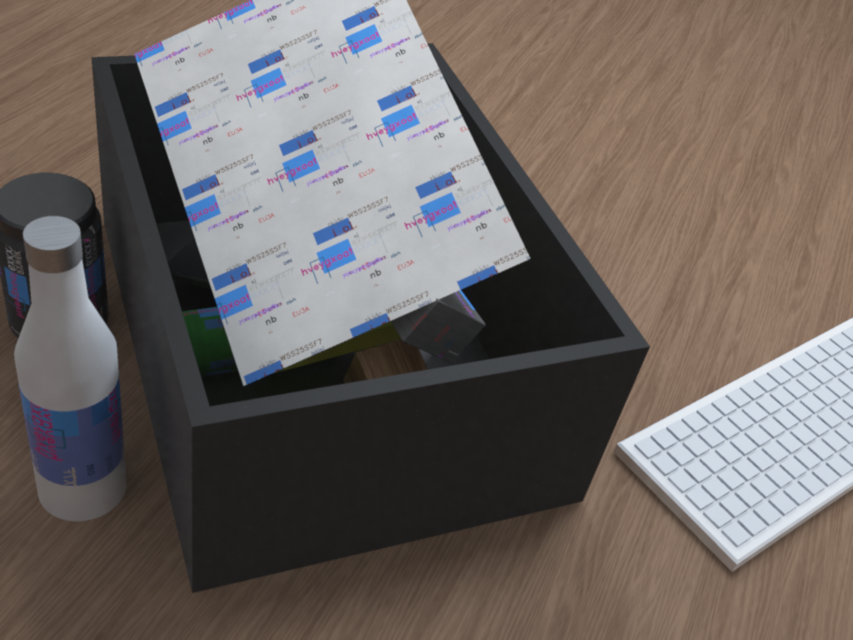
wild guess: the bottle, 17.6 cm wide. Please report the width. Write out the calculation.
Distance from the camera ≈ 61.2 cm
Endpoints: (17, 376), (116, 360)
Apparent size = sqrt((116 - 17)^2 + (376 - 360)^2) = 100 px
Focal length ≈ 1000 px
Actual size = distance from the camera * apparent size / focal length = 61.2 * 100 / 1000 = 6.1 cm
